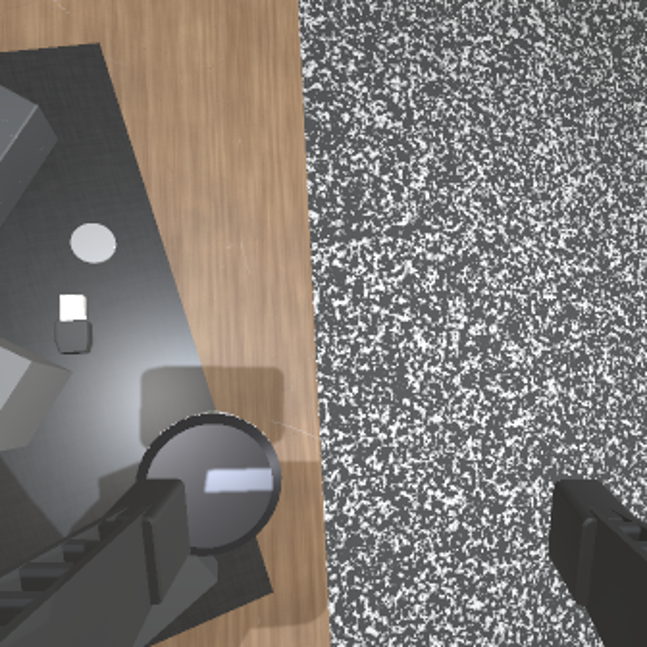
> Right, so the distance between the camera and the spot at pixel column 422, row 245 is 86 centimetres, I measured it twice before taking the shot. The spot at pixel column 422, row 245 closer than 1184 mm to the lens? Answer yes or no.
Yes
